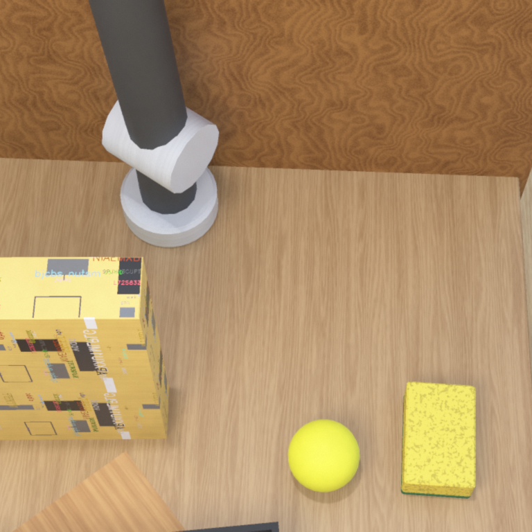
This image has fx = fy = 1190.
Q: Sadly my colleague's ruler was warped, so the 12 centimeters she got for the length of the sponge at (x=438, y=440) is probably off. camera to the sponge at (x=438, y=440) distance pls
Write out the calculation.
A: Actual size ~ 10.6 cm
Endpoints: (437, 496), (441, 384)
Size in pixels = sqrt((441 - 437)**2 + (496 - 384)**2) = 112 px
Depth = focal length * actual size / size in pixels = 1190 * 10.6 / 112 = 112.6 cm
